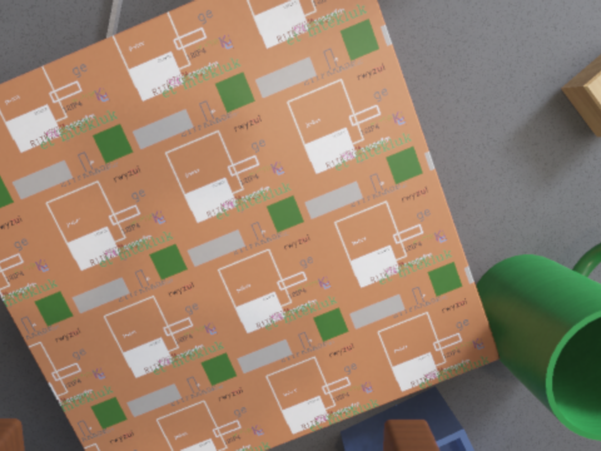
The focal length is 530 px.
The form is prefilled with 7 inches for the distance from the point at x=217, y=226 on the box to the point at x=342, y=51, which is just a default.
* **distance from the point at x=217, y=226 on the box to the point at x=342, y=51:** 4 inches
